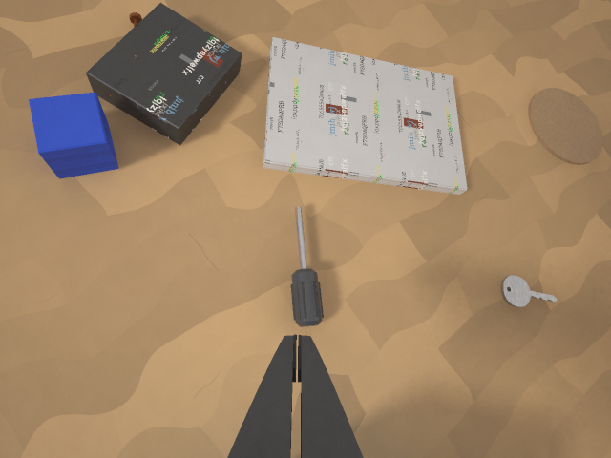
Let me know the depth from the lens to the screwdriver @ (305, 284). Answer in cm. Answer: Its depth is about 26.8 centimetres.
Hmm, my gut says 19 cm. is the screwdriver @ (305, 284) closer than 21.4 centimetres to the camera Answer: No.
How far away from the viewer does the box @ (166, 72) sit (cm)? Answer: It's roughly 28.6 centimetres from the lens.
